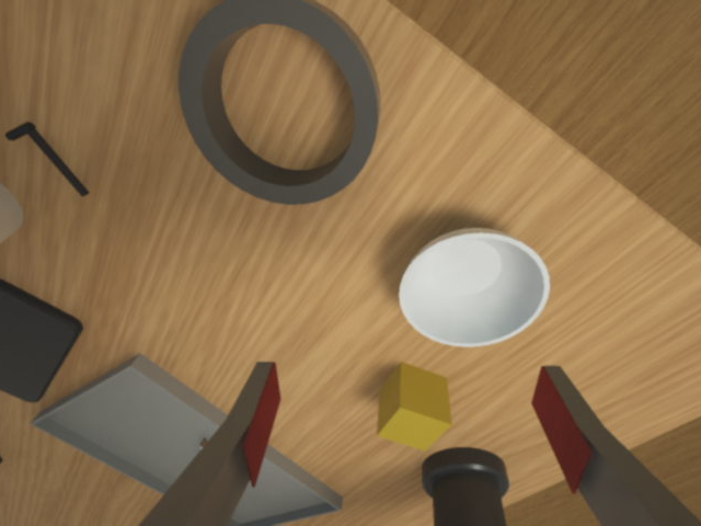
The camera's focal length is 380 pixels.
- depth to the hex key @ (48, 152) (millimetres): 241
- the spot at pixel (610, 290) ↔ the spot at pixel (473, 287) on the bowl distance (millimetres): 94
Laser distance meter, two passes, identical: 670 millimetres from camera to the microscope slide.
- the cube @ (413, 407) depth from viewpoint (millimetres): 287
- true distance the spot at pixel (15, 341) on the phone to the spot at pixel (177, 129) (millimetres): 270
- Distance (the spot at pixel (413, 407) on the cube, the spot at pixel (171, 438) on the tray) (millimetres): 294
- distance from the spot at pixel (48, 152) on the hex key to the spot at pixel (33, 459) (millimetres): 462
